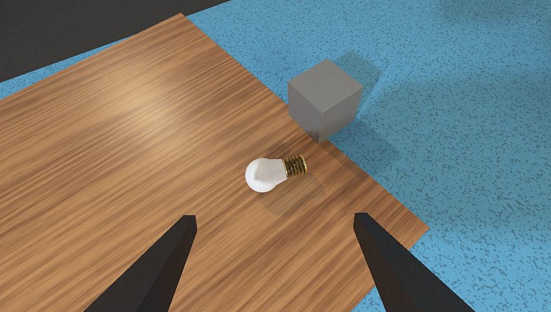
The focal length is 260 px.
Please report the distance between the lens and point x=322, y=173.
0.181 m.

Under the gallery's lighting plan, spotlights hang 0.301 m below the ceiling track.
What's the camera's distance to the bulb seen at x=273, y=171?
0.163 m.

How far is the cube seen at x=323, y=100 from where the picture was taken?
0.168 m.

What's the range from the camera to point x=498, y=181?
0.171 m.

